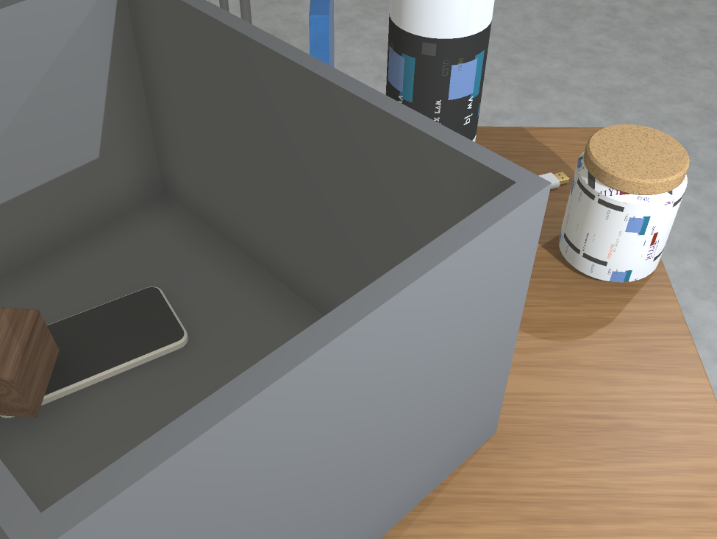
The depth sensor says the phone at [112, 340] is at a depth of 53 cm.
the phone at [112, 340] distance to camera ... 53 cm
